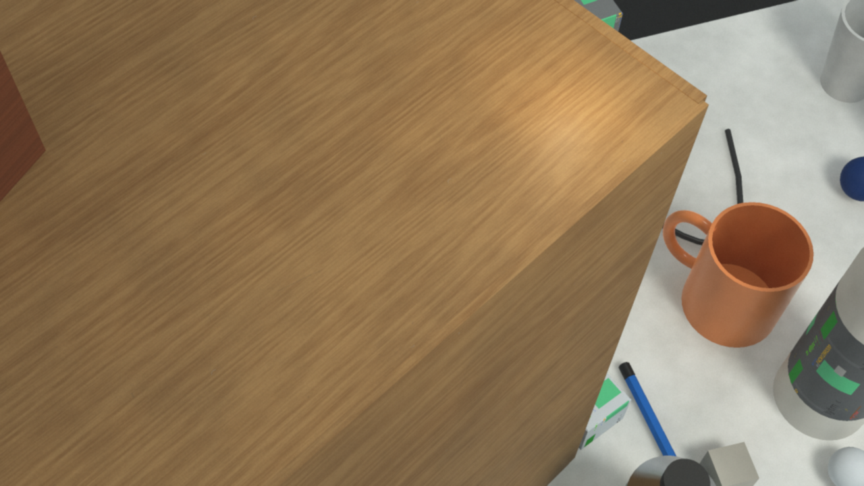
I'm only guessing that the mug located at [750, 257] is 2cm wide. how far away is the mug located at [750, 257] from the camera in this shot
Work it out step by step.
True size ≈ 9.9 cm
Endpoints: (686, 281), (810, 266)
Size in pixels = √((810 - 686)² + (281 - 266)²) = 125 px
Focal length ≈ 1110 px
Depth = focal length · true size / size in pixels = 1110 · 9.9 / 125 = 87.9 cm
